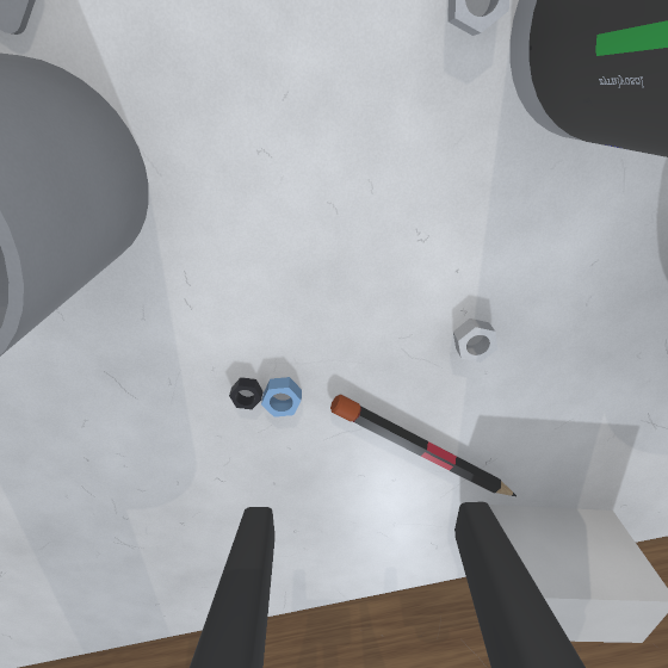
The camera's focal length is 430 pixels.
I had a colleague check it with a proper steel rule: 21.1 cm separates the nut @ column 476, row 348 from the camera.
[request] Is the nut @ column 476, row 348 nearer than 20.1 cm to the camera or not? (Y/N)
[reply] N
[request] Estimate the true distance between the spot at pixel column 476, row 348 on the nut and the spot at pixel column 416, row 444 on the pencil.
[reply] about 6.2 cm
